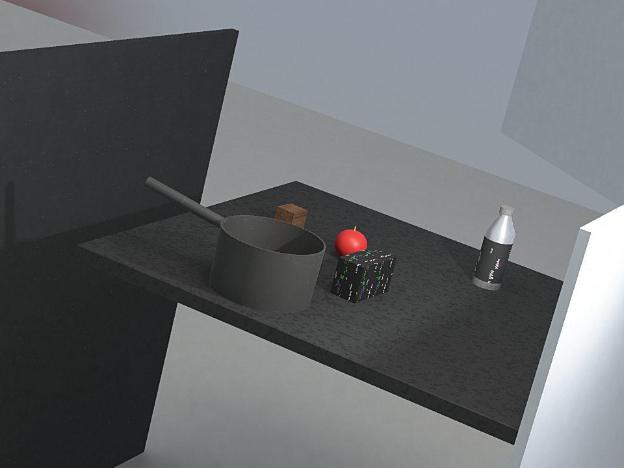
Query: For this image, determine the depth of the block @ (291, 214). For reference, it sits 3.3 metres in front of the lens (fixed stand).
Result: 3.3 metres.
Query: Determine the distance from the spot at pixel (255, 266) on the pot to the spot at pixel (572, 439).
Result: Roughly 0.67 metres.
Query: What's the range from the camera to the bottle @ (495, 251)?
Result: Roughly 3.24 metres.
